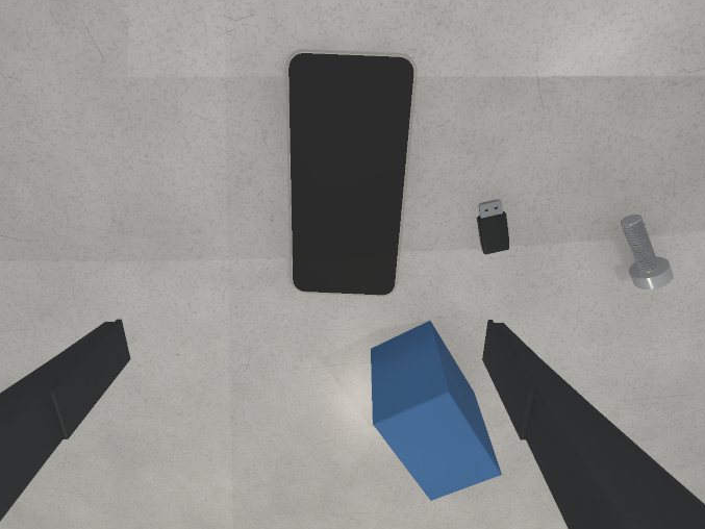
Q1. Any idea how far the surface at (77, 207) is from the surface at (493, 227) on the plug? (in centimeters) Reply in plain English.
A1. Looks like 27.5 centimeters.

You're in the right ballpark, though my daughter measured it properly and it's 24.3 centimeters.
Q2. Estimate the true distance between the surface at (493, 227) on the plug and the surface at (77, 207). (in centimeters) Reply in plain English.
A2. Straight line: 24.3 centimeters.

